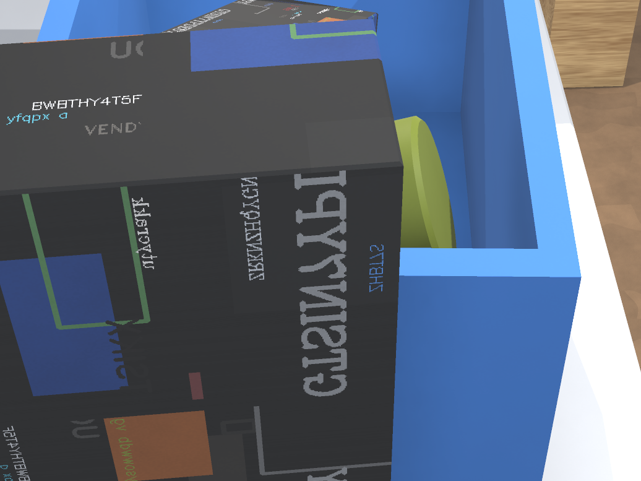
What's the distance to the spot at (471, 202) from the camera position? Approx. 63.7 centimeters
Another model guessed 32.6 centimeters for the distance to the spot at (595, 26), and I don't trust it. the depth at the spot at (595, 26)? Approx. 188.6 centimeters
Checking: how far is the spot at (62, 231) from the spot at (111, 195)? Approx. 1.6 centimeters
